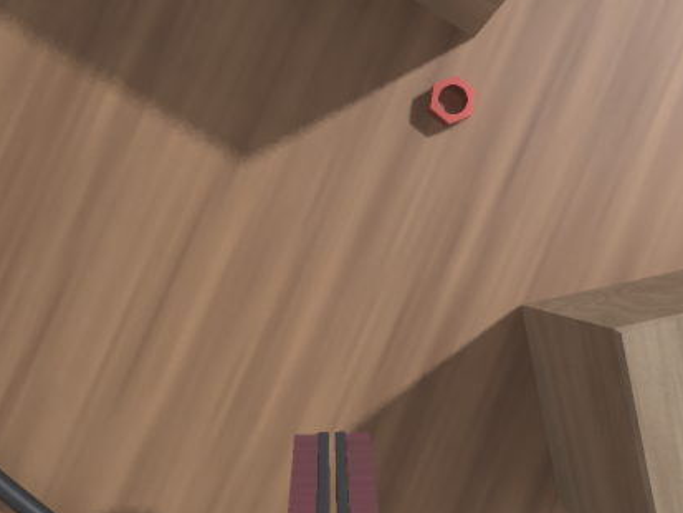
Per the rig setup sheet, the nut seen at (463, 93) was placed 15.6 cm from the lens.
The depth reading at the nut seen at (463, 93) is 15.6 cm.
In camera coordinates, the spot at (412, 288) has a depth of 15.9 cm.
